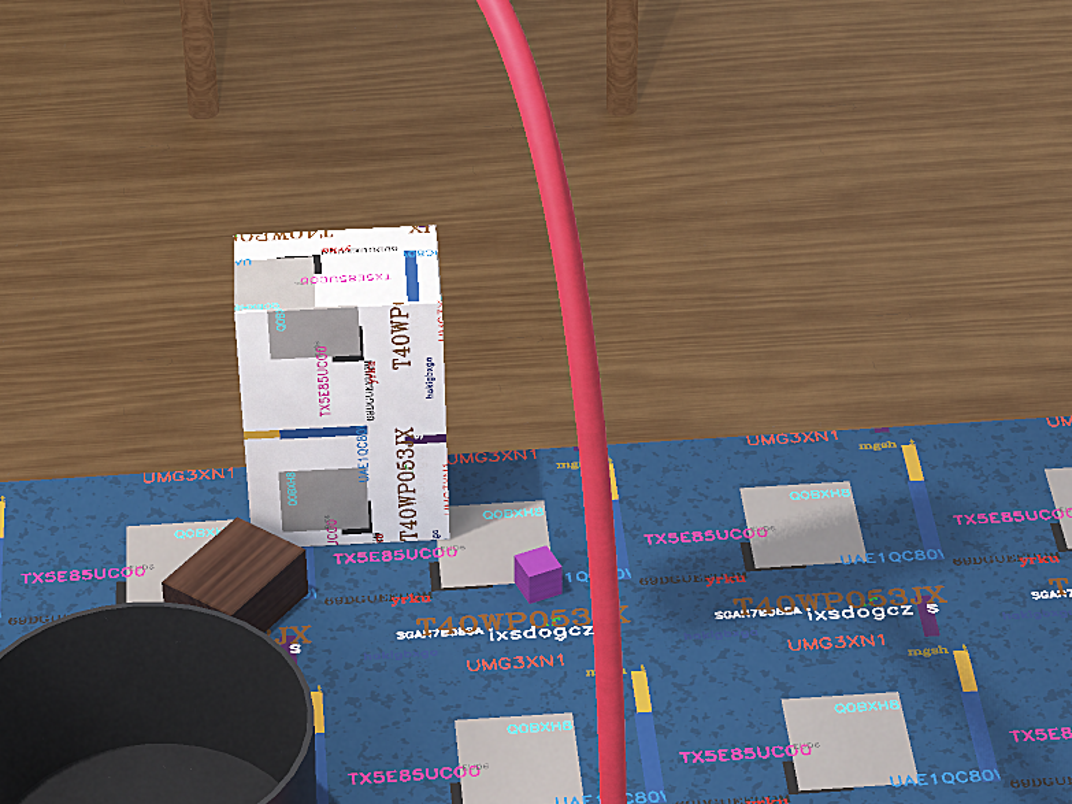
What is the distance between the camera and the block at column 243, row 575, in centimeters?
Looks like 195 cm.
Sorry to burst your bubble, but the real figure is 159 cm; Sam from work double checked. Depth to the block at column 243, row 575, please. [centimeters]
That's 159 cm.
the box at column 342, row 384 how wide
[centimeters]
9 cm
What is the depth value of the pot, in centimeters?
The depth is 154 cm.
